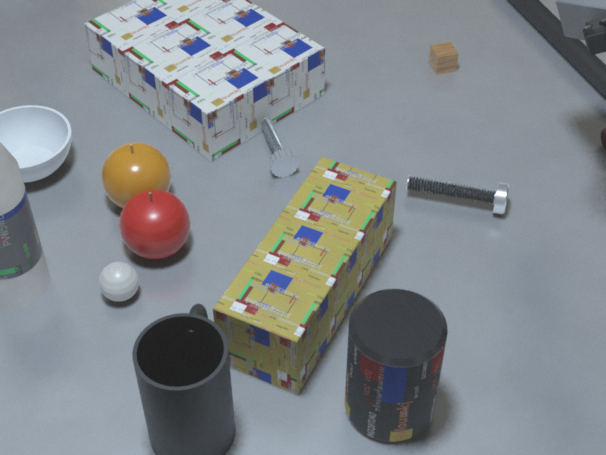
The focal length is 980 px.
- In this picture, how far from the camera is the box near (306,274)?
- about 814 mm
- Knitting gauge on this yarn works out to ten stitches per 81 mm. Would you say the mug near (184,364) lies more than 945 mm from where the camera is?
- no
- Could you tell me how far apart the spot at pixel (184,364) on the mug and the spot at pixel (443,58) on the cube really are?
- about 508 mm
